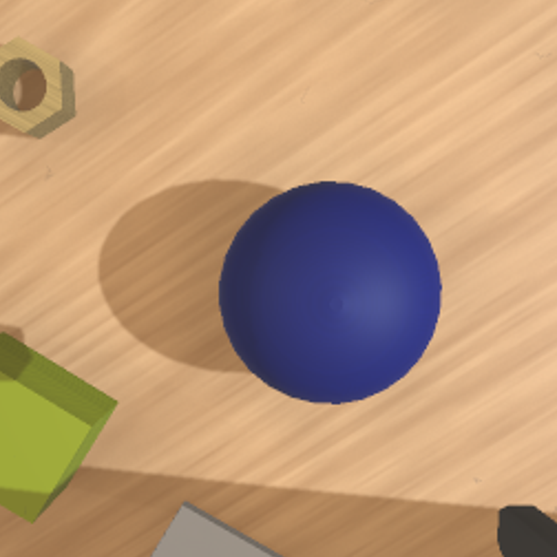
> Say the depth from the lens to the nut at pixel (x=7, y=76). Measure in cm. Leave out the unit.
22.5
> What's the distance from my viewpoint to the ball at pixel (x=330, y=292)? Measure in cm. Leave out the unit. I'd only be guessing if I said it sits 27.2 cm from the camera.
16.6
